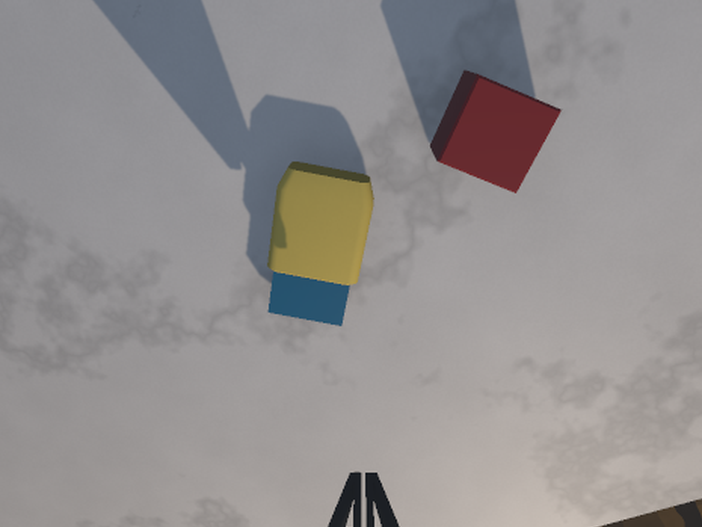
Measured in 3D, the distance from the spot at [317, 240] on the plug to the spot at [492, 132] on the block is 5.5 centimeters.
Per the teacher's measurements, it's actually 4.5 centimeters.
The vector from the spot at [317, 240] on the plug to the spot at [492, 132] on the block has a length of 4.5 centimeters.
